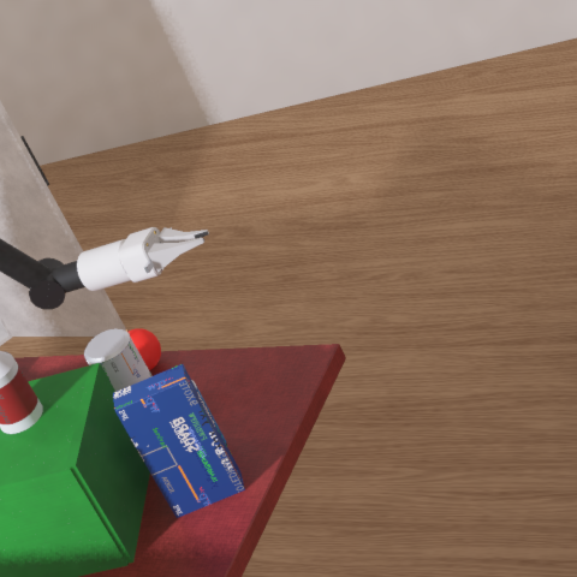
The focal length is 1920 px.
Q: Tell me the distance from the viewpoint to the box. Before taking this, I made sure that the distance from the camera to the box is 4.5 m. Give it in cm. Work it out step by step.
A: Depth = 450.0 cm (given)
There's nothing to calculate: the depth is 450.0 cm.
